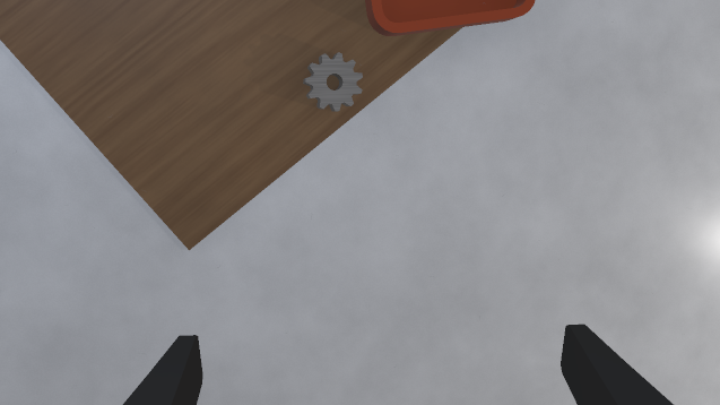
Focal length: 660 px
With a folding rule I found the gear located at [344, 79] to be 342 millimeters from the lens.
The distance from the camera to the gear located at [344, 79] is 342 millimeters.
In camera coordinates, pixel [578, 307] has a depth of 401 millimeters.
